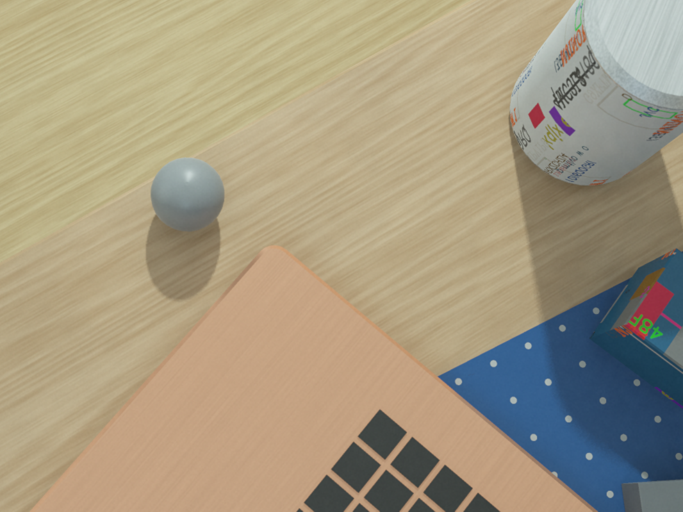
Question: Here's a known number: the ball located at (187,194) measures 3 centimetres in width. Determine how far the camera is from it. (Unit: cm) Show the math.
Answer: Actual span: about 3.0 cm (as stated)
Endpoints: (150, 194), (223, 194)
Span in pixels = 223 - 150 = 73 px
Focal length: about 990 px
Depth = focal length * actual span / span in pixels = 990 * 3.0 / 73 = 40.7 cm
